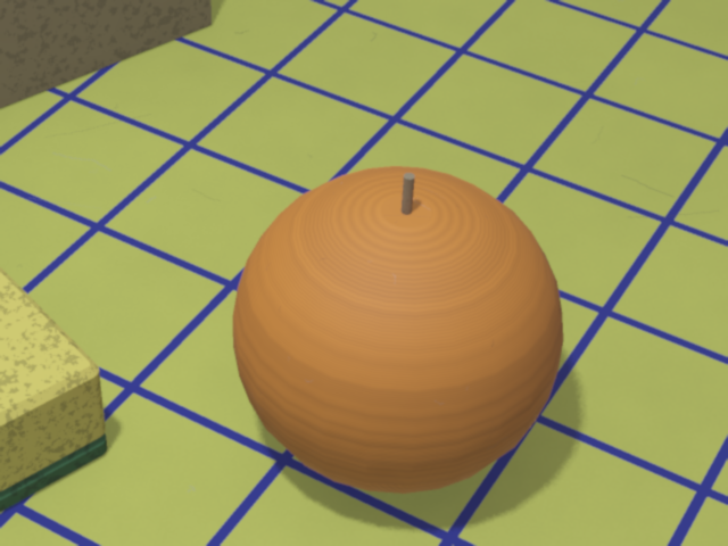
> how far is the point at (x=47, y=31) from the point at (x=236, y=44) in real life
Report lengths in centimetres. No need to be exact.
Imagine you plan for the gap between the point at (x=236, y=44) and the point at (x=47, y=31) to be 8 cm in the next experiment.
7
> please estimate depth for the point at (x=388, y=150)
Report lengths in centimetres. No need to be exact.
49
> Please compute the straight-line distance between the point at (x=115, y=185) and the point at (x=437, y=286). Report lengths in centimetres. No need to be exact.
16
